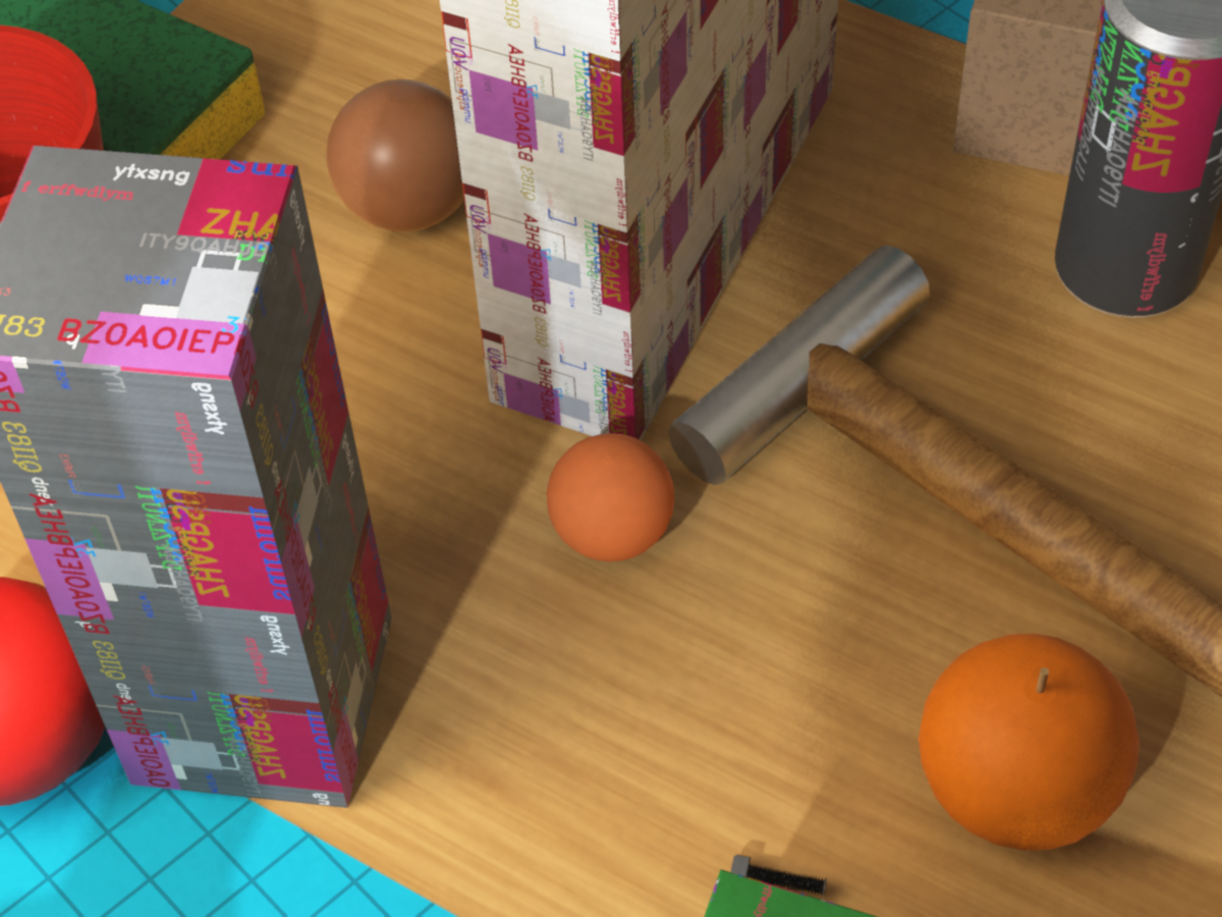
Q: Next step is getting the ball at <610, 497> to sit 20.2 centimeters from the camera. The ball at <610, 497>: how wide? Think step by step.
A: Distance from the camera ~ 71.9 cm
Edge pixels: (547, 497), (673, 497)
Apparent size = 673 - 547 = 126 px
Focal length ~ 2180 px
Real size = distance from the camera * apparent size / focal length = 71.9 * 126 / 2180 = 4.2 cm
